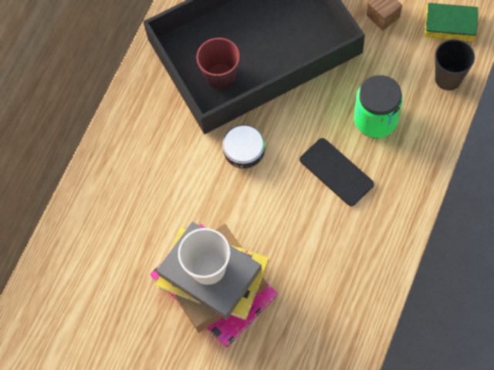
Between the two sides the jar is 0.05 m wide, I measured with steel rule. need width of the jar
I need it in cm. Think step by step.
Physical size = 5.0 cm, as given
No estimate is needed, so the answer is 5.0 cm.
